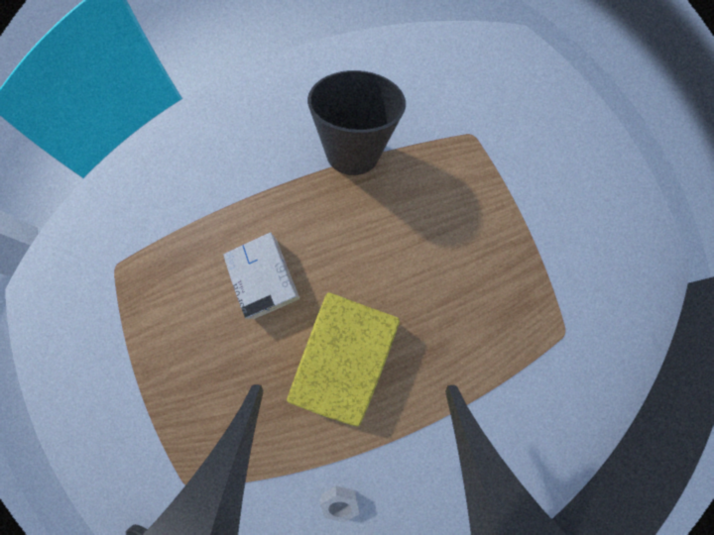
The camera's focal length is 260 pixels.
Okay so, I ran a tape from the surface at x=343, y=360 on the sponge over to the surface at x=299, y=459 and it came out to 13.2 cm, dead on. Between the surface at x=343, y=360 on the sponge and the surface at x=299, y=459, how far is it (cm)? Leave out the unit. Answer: 13.2
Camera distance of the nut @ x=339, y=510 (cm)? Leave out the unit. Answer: 20.5
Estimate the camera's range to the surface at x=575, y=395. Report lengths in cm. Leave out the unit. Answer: 25
